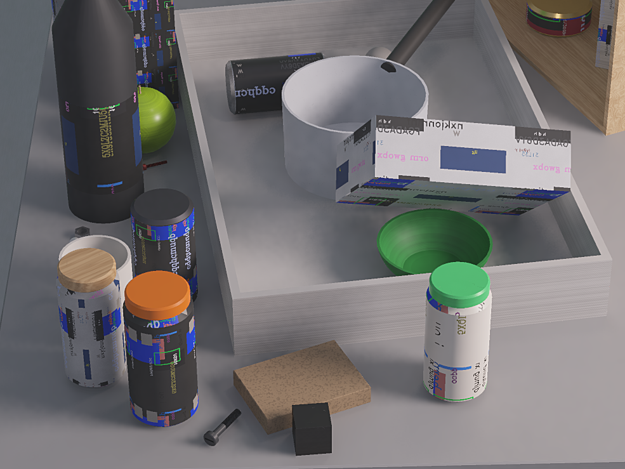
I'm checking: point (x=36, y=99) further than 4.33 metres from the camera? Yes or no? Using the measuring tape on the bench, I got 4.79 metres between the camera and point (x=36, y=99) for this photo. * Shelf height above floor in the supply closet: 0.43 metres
yes

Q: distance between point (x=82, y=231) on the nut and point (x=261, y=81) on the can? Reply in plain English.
I get 0.37 metres.

